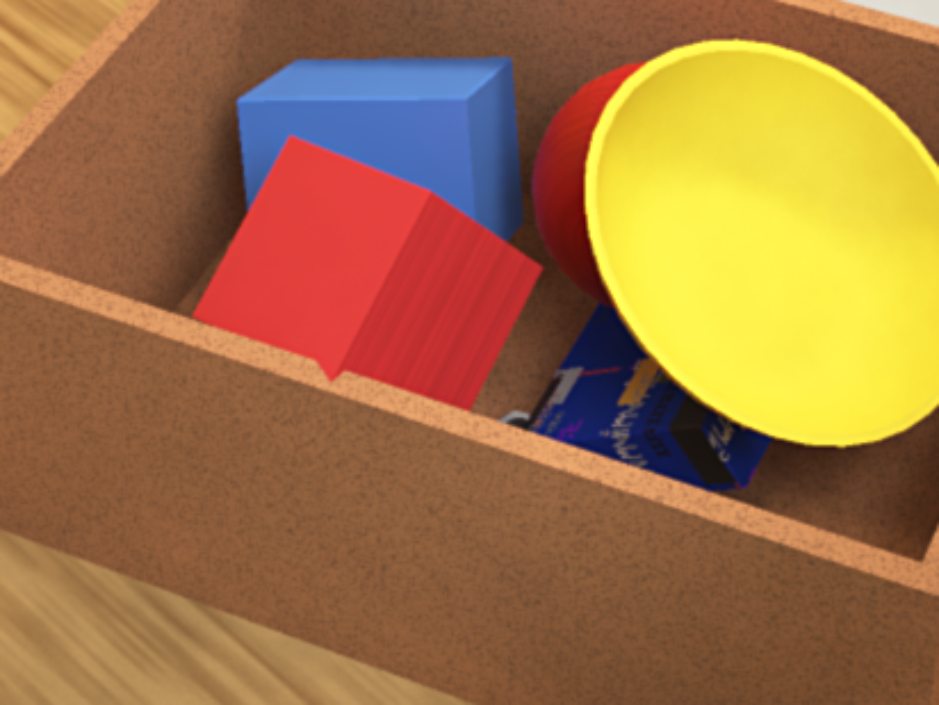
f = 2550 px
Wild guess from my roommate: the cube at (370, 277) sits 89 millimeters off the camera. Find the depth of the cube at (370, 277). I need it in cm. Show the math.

True size ≈ 7.8 cm
Edges: (244, 221), (499, 348)
Size in pixels = √((499 − 244)² + (348 − 221)²) = 285 px
Distance = focal length × true size ÷ size in pixels = 2550 × 7.8 ÷ 285 = 69.8 cm
